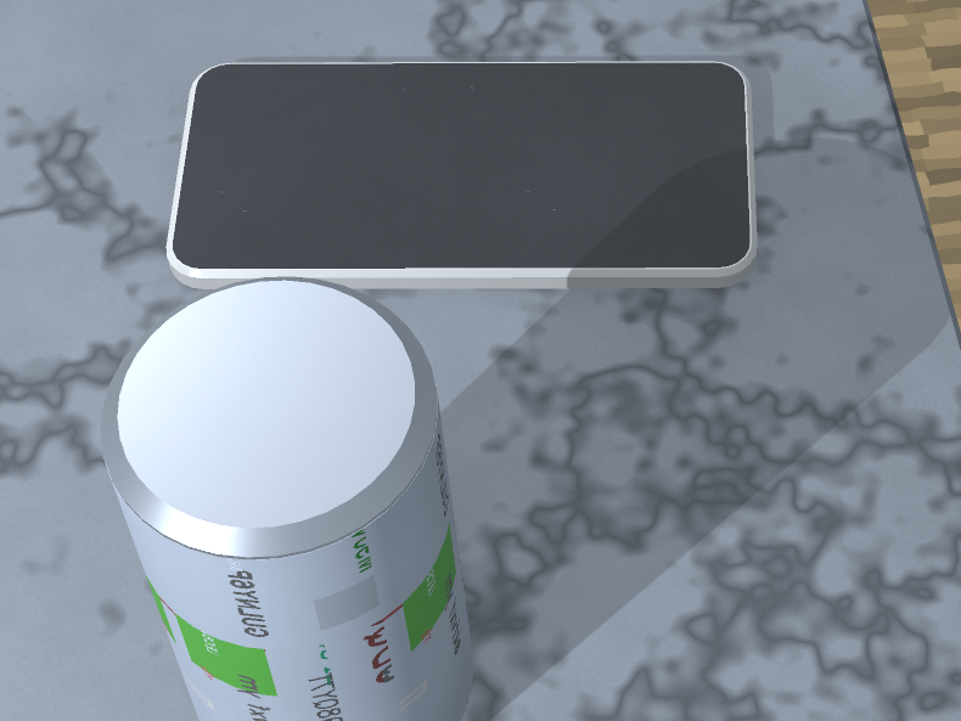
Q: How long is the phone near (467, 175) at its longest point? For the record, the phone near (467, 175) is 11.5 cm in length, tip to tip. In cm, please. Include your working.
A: Actual size = 11.5 cm (from the question)
So the length is 11.5 cm.
